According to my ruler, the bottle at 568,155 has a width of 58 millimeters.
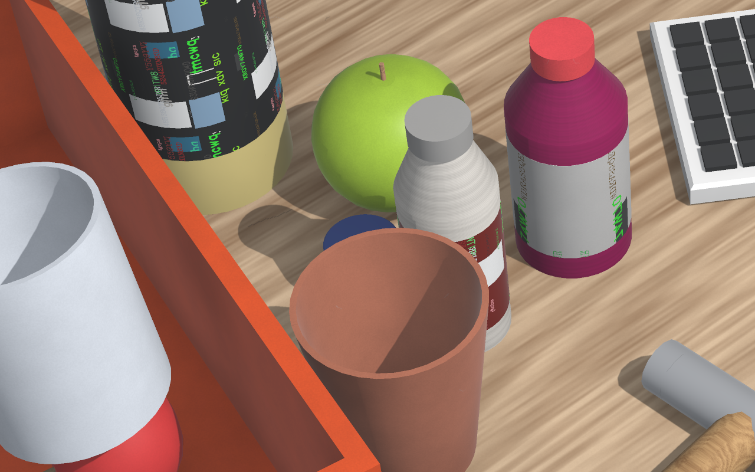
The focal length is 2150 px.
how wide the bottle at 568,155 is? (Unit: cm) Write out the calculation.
True size ≈ 5.8 cm, as given
Answer: 5.8 cm
